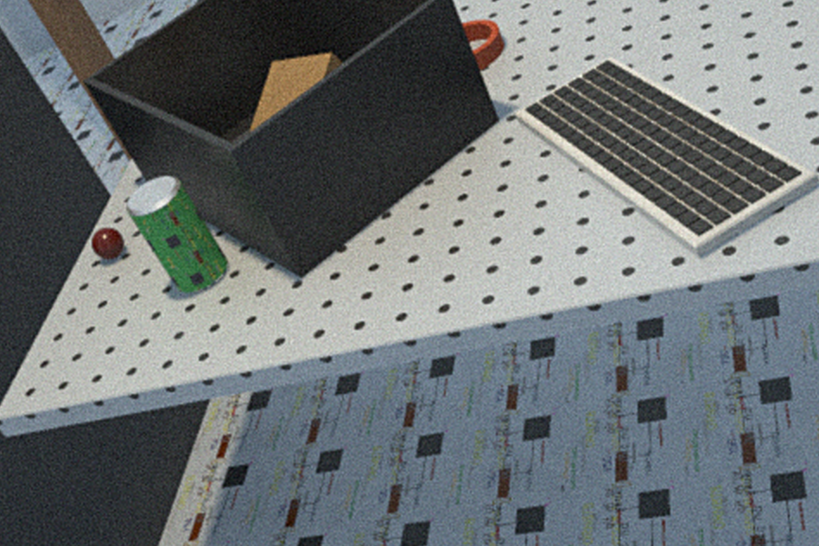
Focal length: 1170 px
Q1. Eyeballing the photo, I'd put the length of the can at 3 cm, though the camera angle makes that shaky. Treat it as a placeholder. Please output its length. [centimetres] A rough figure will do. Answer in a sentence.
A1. The span of the can along its longest direction is 13 cm.

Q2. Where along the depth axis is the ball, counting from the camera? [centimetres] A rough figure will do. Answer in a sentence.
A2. The distance between the lens and the ball is 143 cm.

